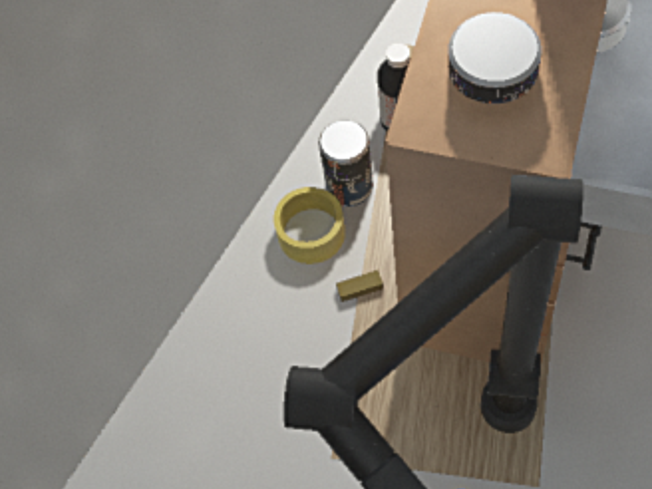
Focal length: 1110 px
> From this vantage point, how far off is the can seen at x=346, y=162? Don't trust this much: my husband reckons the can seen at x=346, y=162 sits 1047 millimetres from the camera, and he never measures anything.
1420 millimetres.
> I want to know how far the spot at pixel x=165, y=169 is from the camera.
2666 millimetres.
